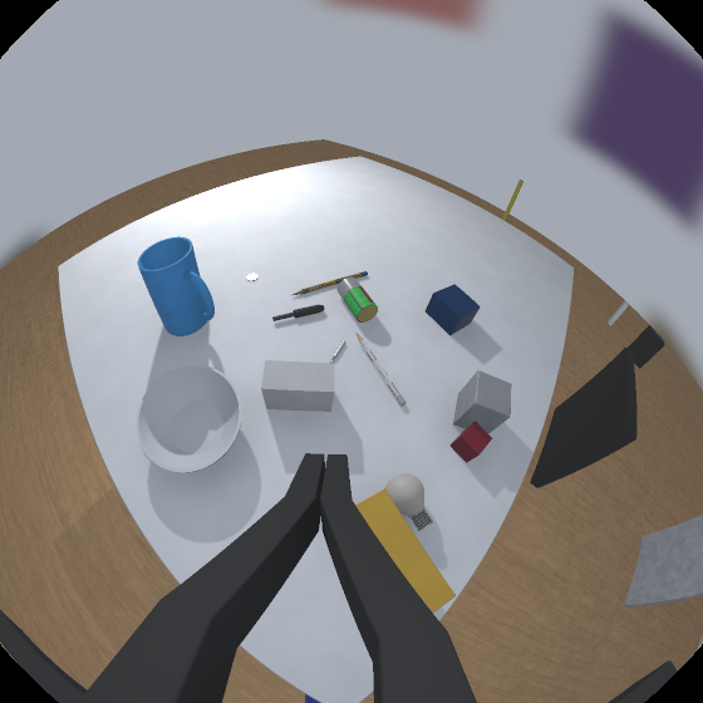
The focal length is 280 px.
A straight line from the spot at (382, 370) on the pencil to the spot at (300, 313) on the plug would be 13.2 cm long.
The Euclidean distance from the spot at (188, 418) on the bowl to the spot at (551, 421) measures 183 cm.
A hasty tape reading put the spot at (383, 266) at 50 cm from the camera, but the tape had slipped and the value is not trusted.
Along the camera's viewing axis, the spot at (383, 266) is 48.1 cm out.
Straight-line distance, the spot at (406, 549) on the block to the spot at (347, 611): 9.3 cm.
